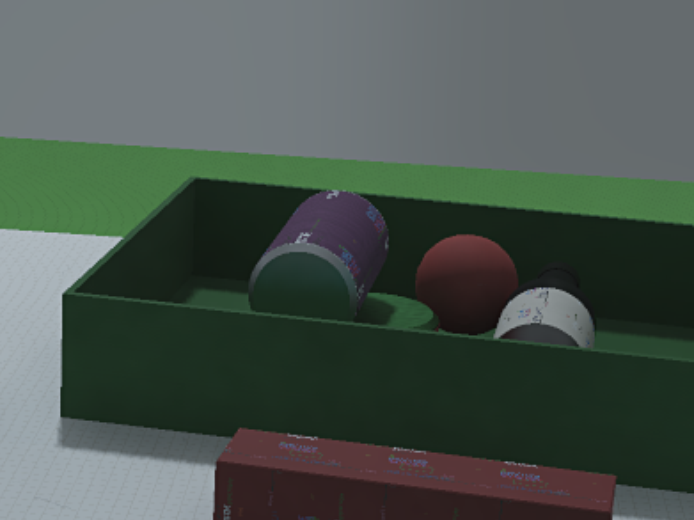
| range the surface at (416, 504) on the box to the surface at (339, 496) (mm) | 38 |
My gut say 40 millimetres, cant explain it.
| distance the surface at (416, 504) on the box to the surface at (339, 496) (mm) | 38 |
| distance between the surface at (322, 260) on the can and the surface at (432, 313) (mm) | 125 |
